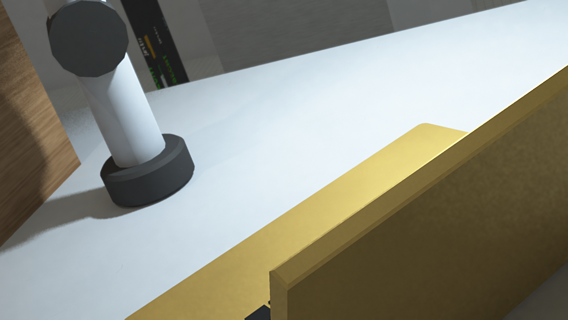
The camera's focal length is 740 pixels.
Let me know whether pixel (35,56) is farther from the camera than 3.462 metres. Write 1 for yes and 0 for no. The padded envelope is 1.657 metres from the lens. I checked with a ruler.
1.
